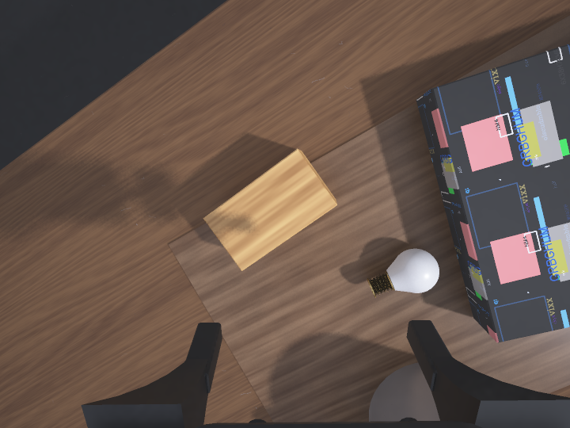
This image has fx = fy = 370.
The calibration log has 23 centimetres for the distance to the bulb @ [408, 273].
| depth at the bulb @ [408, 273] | 23 centimetres |
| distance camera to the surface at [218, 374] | 28.6 centimetres |
